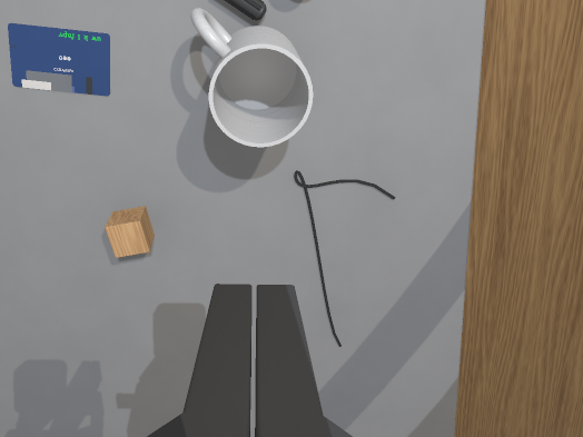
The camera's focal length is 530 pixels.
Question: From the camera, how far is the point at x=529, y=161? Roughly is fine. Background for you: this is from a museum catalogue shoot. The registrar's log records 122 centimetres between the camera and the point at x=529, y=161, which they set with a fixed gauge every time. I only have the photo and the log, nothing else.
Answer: 122 centimetres

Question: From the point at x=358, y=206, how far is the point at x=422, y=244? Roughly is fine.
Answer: about 7 centimetres

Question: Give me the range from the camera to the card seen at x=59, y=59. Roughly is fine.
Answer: about 36 centimetres

